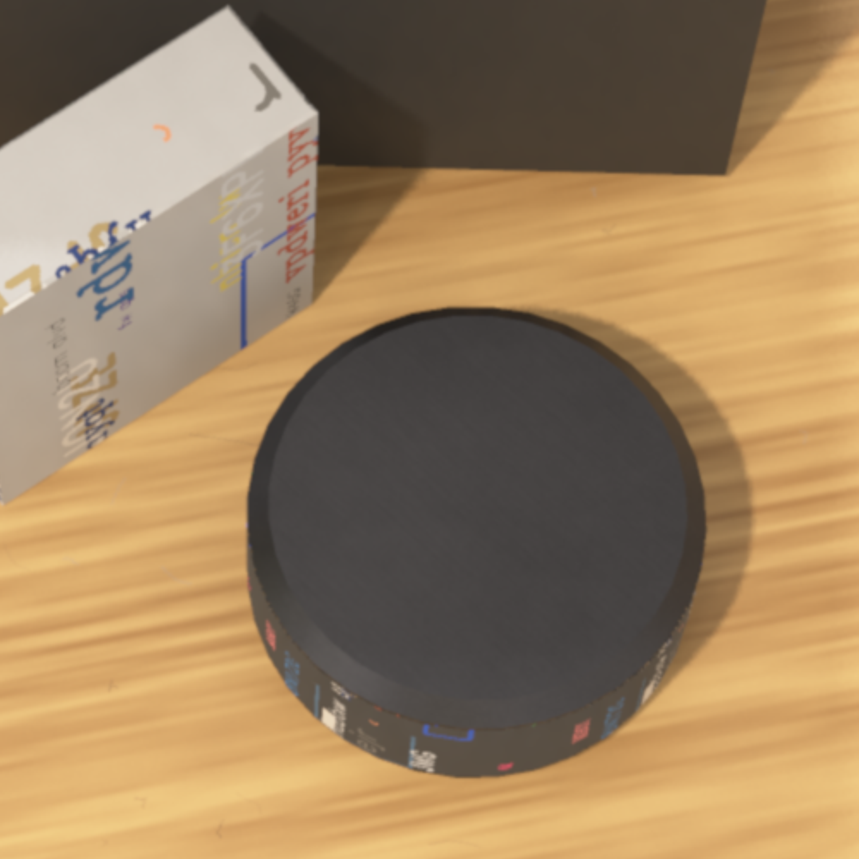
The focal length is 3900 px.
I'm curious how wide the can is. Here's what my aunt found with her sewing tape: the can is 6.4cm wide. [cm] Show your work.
Actual span = 6.4 cm (as stated)
Answer: 6.4 cm
